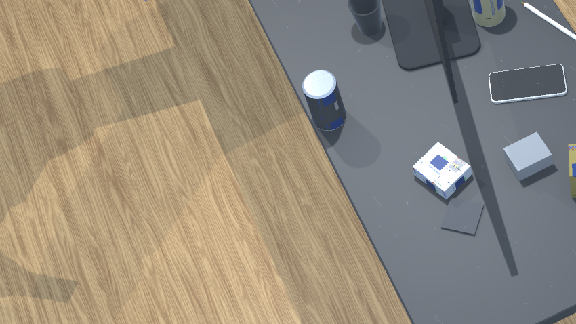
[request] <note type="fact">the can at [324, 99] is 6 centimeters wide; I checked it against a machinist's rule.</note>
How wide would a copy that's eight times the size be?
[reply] 48 centimeters.
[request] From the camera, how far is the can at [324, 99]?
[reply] Roughly 278 centimeters.
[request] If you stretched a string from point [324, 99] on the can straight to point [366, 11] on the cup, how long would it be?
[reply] Roughly 27 centimeters.
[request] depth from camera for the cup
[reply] Roughly 299 centimeters.
